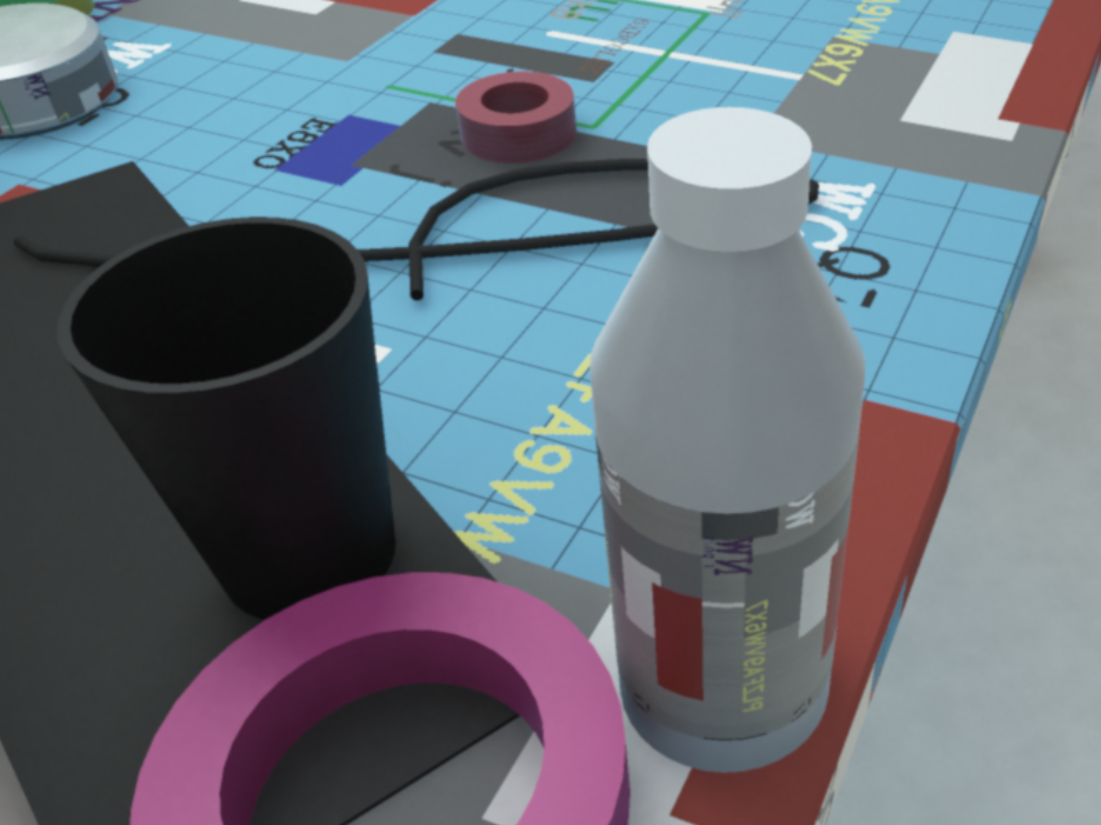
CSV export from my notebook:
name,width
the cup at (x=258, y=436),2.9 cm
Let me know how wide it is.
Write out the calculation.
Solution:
Actual size = 2.9 cm (as stated)
No estimate is needed, so the answer is 2.9 cm.
